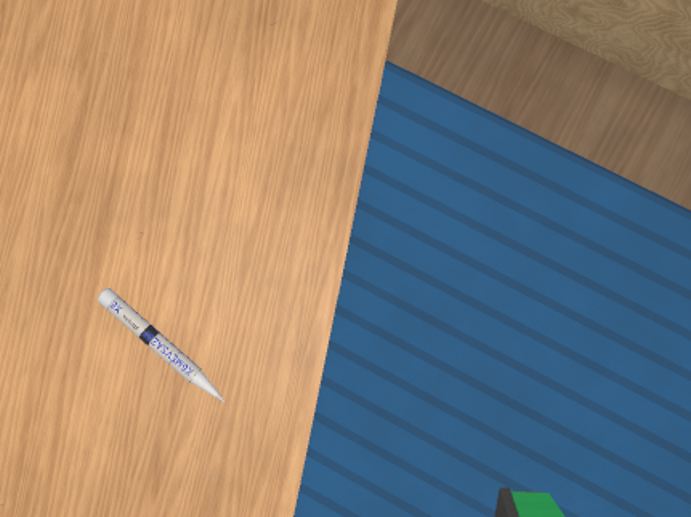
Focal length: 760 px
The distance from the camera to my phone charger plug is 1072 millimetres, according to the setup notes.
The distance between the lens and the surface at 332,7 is 414 millimetres.
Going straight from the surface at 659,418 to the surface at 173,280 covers 260 millimetres.
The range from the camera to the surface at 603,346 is 396 millimetres.
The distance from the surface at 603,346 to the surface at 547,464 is 67 millimetres.
